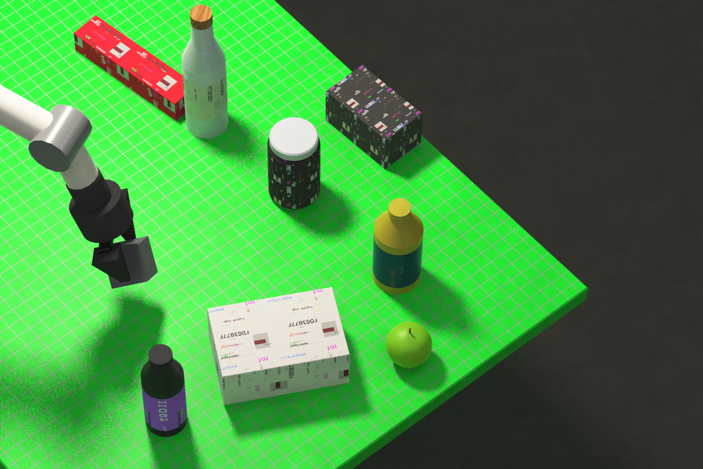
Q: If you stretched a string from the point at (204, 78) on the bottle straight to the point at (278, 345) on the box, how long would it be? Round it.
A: 0.4 m.
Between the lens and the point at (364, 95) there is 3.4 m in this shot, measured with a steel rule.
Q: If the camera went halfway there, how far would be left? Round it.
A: 1.7 m.
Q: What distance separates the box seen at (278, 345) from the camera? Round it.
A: 3.1 m.
